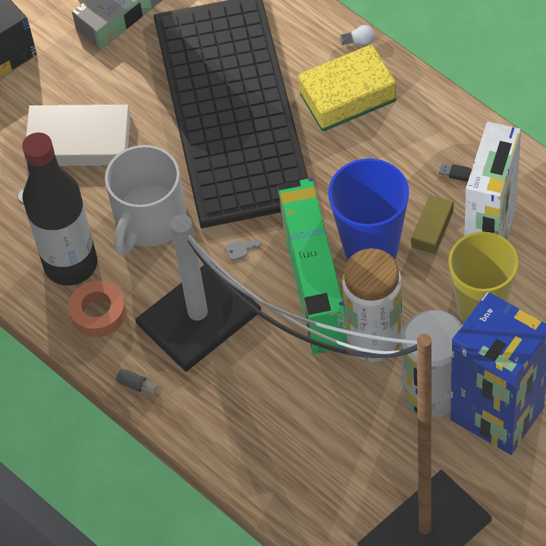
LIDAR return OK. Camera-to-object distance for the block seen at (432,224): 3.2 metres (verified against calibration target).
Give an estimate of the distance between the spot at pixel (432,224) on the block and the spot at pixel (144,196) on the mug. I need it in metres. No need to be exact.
Taking depth into account, the spot at pixel (432,224) on the block and the spot at pixel (144,196) on the mug are 0.4 metres apart.
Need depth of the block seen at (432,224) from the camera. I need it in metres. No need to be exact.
The range from the camera to the block seen at (432,224) is 3.2 metres.
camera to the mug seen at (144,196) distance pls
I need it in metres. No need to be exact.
The camera sees the mug seen at (144,196) at a depth of 3.3 metres.
